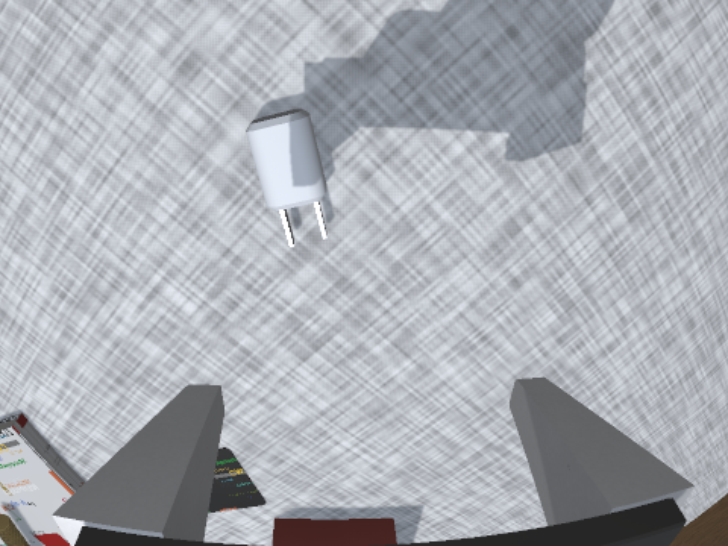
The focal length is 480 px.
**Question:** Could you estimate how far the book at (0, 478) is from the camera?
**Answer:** 0.227 m.

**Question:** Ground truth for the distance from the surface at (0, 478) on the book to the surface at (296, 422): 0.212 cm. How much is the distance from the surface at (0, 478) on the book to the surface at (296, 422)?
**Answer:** About 0.212 m, going by the photo. Is 0.212 cm a typo?

